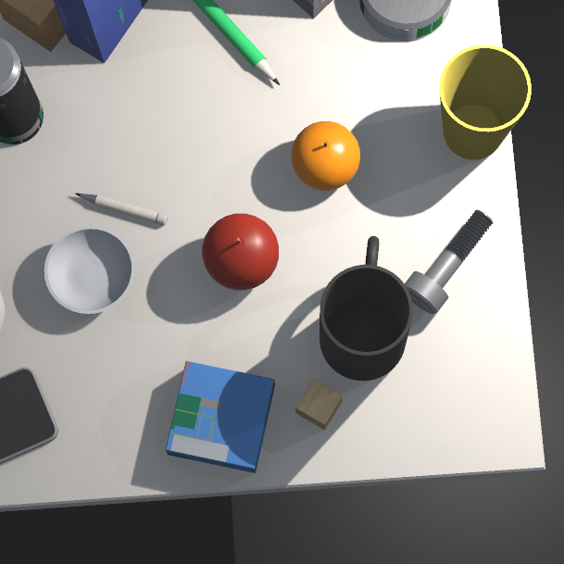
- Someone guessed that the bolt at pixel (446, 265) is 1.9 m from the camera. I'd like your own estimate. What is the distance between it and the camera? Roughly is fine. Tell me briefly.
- Around 1.5 m.
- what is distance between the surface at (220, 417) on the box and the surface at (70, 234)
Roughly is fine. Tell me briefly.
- Around 0.2 m.
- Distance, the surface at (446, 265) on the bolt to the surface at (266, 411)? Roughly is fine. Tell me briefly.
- Close to 0.2 m.
